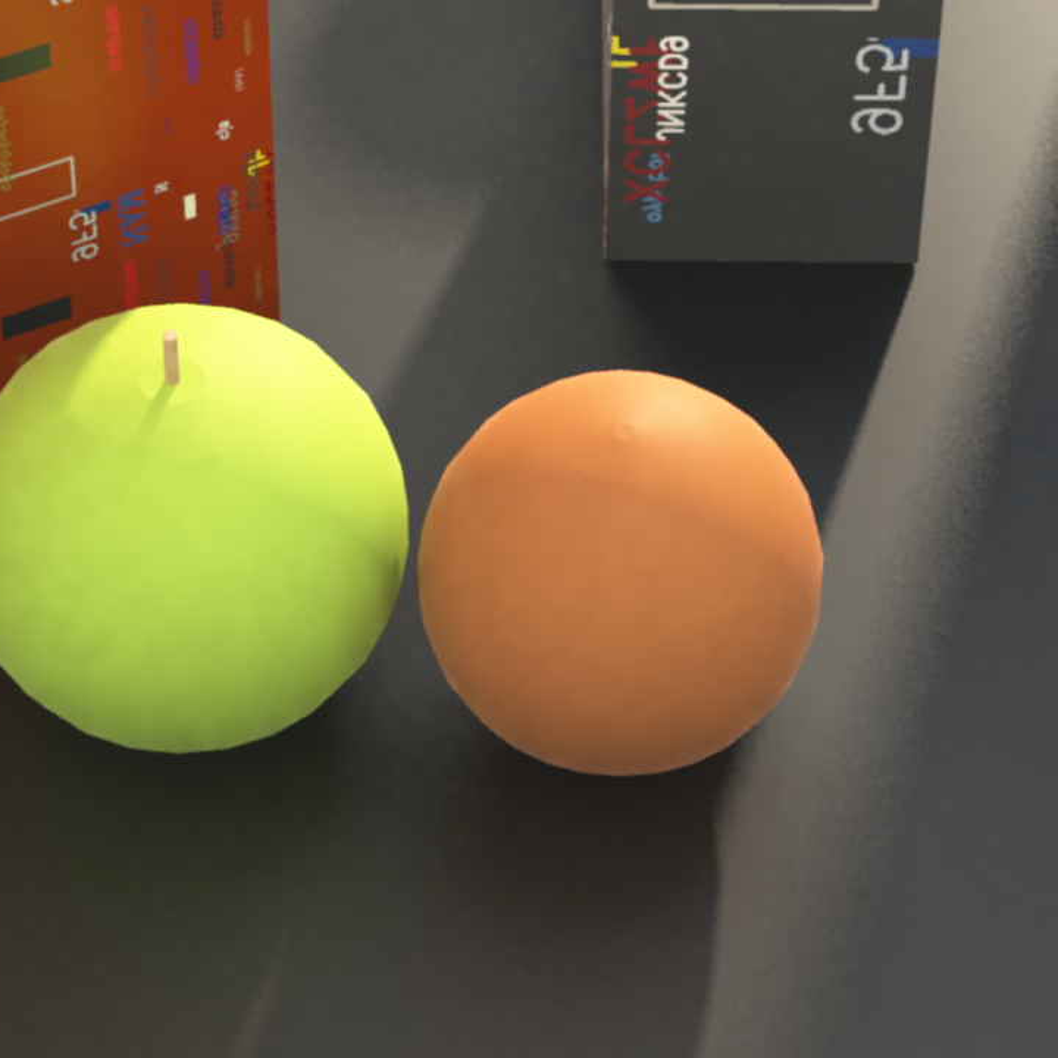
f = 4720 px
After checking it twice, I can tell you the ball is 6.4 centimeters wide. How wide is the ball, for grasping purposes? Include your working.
Actual size = 6.4 cm (given)
There's nothing to calculate: the width is 6.4 cm.
